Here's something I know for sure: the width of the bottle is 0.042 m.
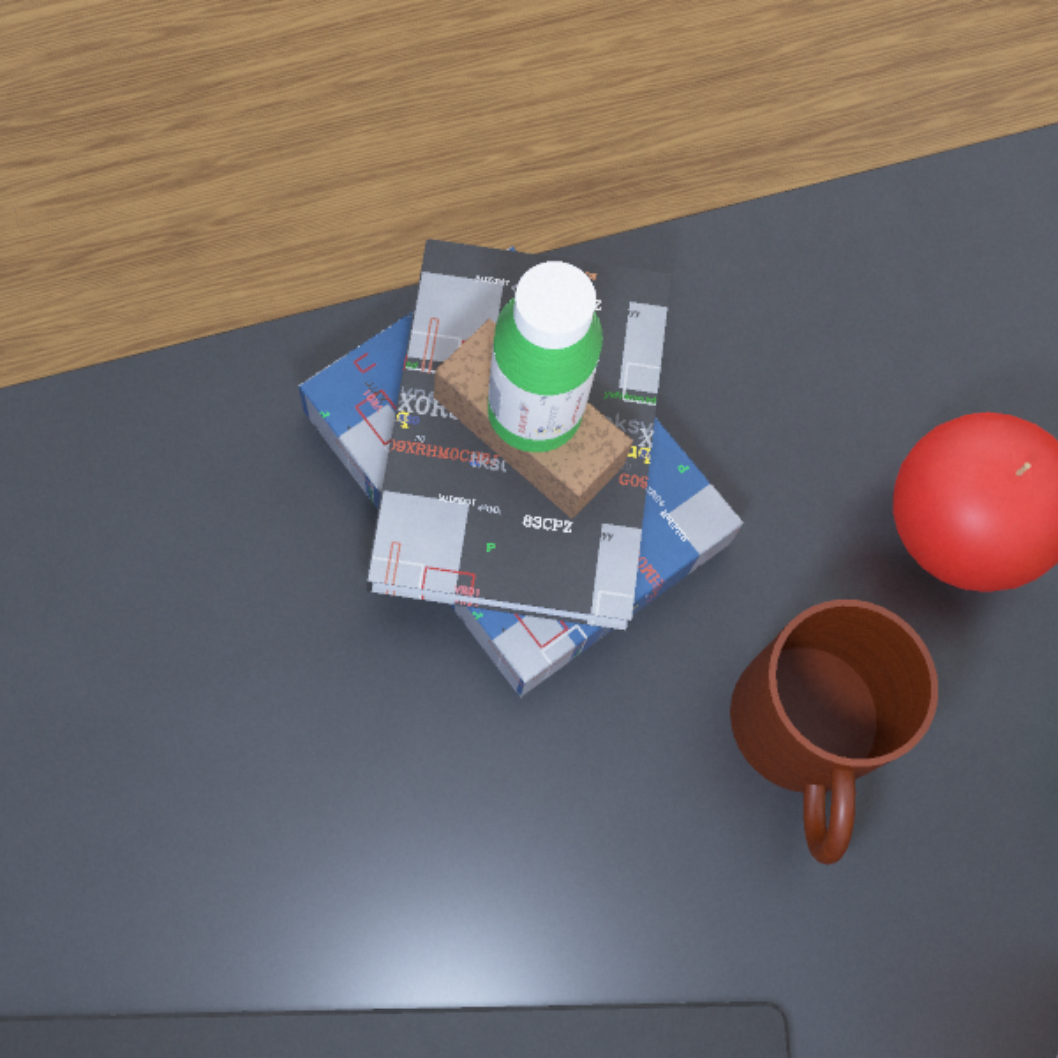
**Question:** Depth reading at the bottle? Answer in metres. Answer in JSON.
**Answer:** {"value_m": 0.577}

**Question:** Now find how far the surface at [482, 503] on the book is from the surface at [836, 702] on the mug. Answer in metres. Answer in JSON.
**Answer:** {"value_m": 0.205}

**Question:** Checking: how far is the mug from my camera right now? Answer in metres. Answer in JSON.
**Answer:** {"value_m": 0.715}

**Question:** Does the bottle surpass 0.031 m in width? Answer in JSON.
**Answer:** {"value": true}

